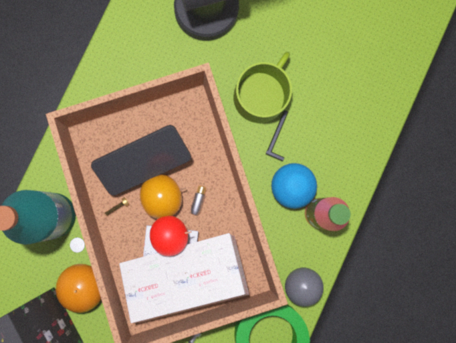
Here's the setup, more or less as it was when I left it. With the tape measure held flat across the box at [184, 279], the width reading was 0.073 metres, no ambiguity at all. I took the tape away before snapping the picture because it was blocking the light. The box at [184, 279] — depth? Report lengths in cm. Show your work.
Real size = 7.3 cm, as given
Endpoints: (176, 255), (190, 309)
Size in pixels = sqrt((190 - 176)^2 + (309 - 255)^2) = 56 px
Focal length ≈ 660 px
Depth = focal length * real size / size in pixels = 660 * 7.3 / 56 = 86.0 cm
